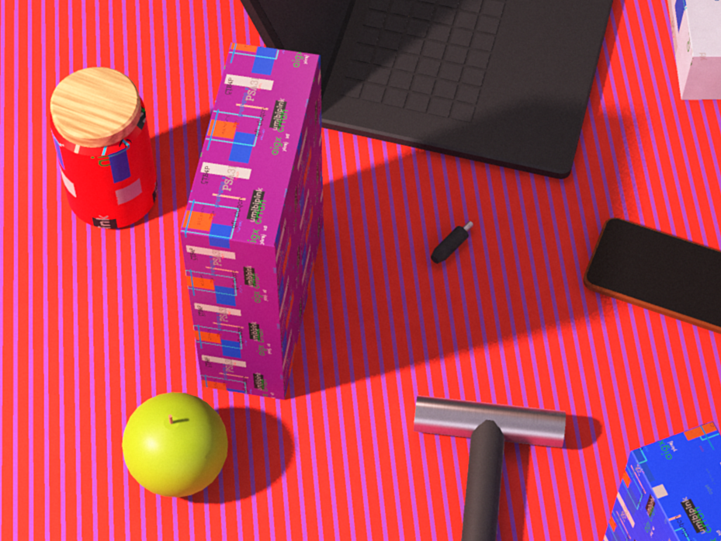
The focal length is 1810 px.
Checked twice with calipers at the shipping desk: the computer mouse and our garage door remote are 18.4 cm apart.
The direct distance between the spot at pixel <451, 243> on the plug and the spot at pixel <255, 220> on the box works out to 27.4 cm.
